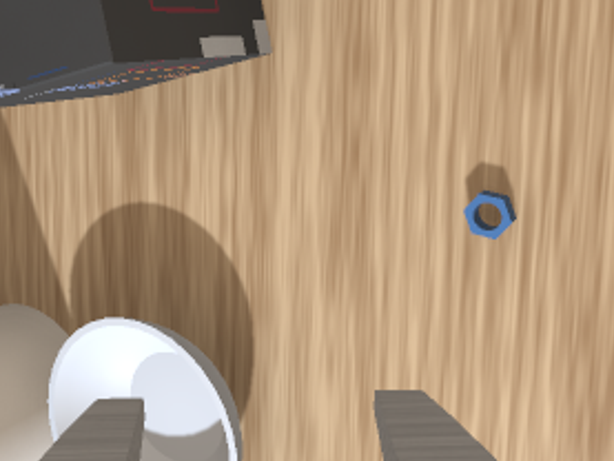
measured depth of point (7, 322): 13.7 in
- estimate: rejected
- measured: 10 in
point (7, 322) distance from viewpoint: 10 in
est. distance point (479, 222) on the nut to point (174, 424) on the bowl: 4.5 in
